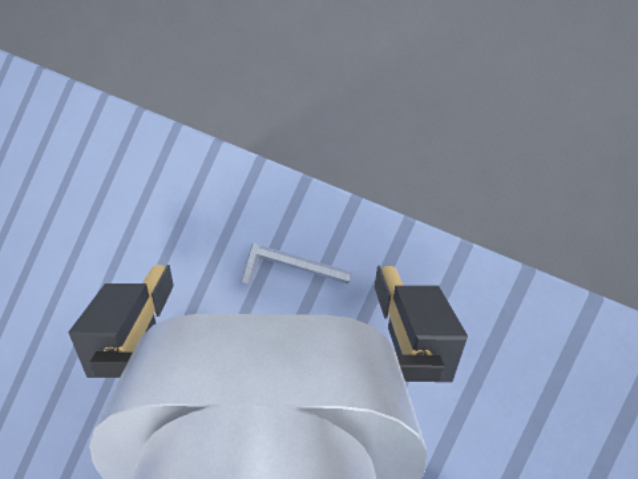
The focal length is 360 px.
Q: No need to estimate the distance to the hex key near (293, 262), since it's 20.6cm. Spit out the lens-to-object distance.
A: 20.6cm
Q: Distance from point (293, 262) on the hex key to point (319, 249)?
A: 1.8cm
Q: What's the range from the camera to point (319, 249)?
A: 21.1cm
